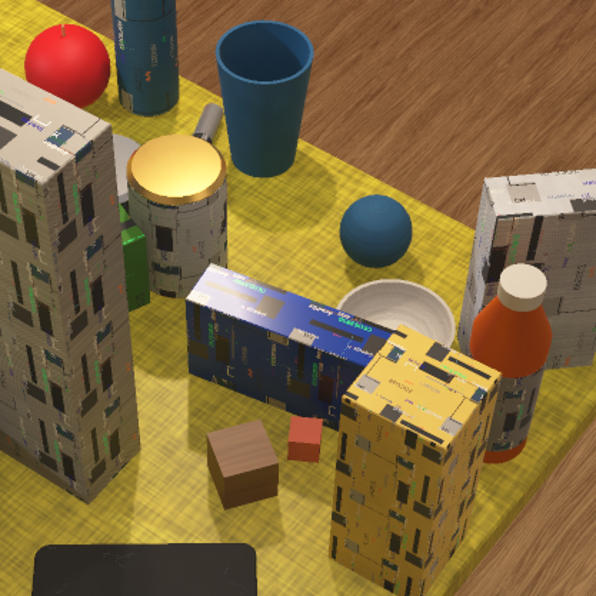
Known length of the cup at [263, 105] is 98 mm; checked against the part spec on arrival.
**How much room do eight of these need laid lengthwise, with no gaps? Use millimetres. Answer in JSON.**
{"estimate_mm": 784}

